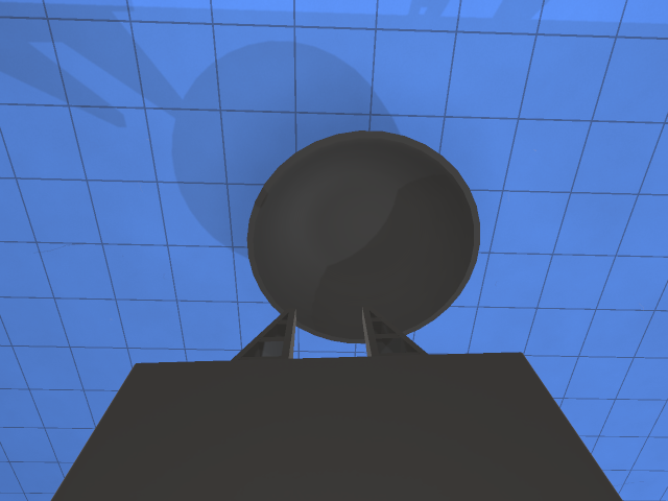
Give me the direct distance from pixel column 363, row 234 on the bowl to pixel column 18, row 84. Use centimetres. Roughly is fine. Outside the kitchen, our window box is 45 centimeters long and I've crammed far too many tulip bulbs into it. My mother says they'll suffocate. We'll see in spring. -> 19
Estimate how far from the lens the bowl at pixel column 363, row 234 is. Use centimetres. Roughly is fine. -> 22
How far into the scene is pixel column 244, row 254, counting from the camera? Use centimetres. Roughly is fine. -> 23
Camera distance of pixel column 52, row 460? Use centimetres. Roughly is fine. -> 30
